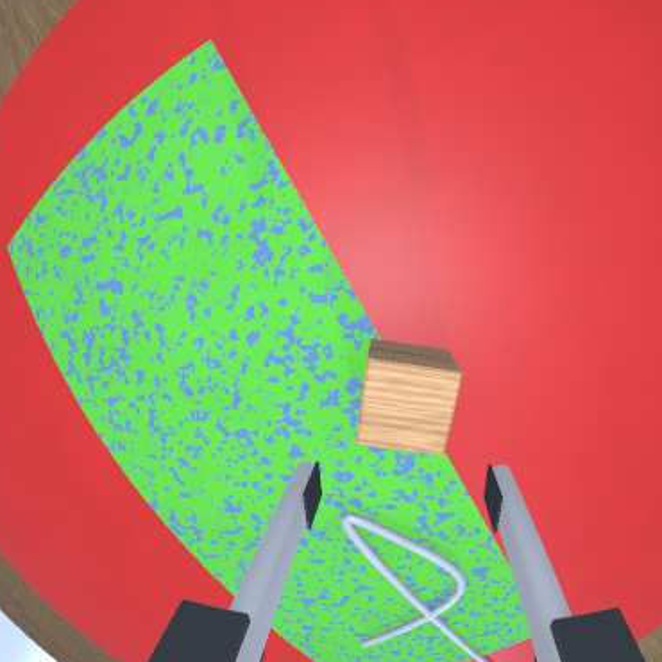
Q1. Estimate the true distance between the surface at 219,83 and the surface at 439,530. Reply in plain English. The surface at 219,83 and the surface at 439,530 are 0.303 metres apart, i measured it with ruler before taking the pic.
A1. The segment joining the surface at 219,83 and the surface at 439,530 has a length of 0.303 metres.

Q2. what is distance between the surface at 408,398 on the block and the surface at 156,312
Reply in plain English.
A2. The distance from the surface at 408,398 on the block to the surface at 156,312 is 0.153 metres.

